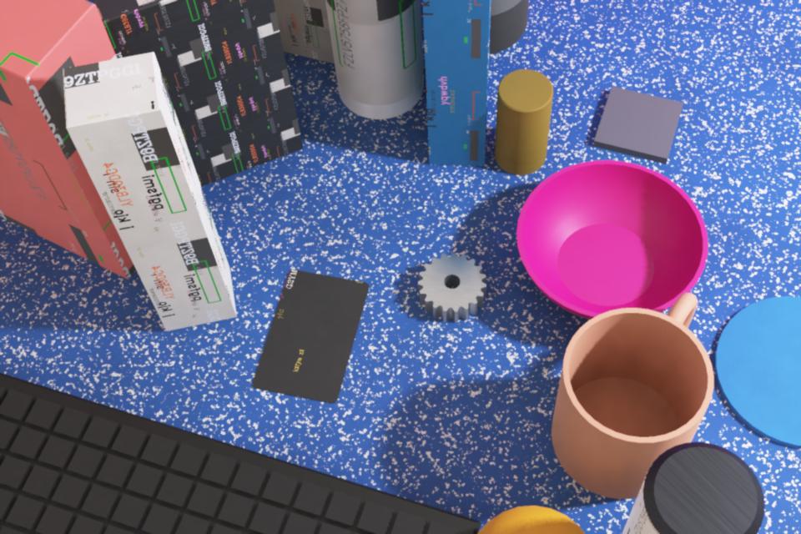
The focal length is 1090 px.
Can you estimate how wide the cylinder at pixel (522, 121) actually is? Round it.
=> roughly 3 cm
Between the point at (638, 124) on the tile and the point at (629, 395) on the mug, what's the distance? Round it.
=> roughly 20 cm
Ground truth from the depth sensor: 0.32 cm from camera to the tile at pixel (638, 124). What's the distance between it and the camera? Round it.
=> It looks closer to 75 cm, so I'd double-check that 0.32 cm.
